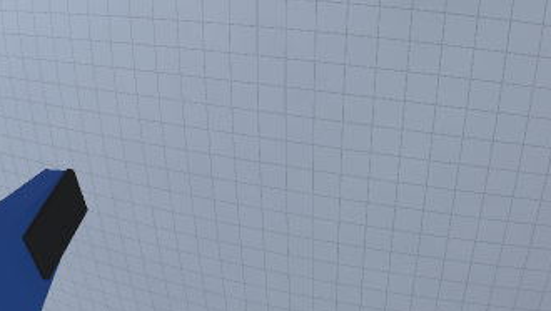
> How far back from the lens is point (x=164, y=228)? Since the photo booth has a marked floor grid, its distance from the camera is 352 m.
352 m can't be right. It looks like about 352 mm.
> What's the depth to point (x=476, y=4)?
~227 mm
